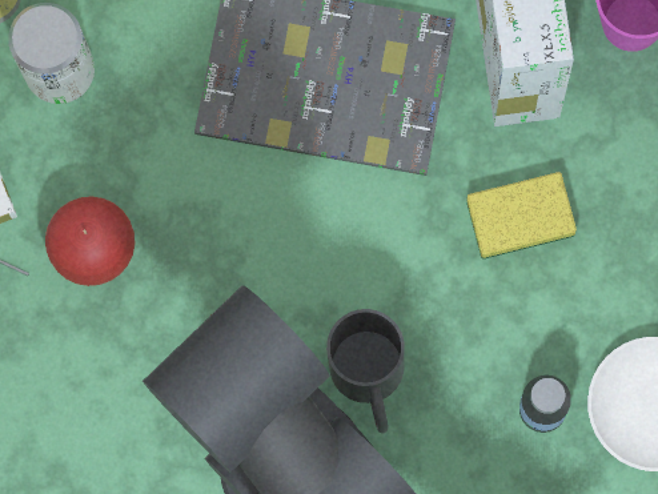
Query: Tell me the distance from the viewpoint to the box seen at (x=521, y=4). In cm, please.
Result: 252 cm
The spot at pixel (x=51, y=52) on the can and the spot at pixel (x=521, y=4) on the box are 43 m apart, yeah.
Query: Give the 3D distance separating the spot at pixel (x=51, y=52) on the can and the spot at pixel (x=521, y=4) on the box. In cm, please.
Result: 43 m can't be right. It looks like about 43 cm.
